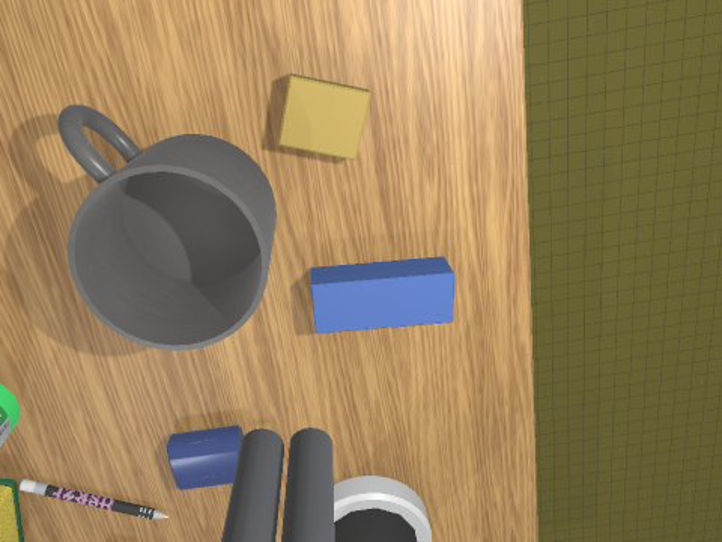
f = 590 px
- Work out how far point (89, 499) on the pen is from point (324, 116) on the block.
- About 315 mm.
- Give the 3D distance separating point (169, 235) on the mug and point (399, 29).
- About 173 mm.
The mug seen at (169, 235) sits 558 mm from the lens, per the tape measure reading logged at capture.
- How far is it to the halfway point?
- 279 mm.
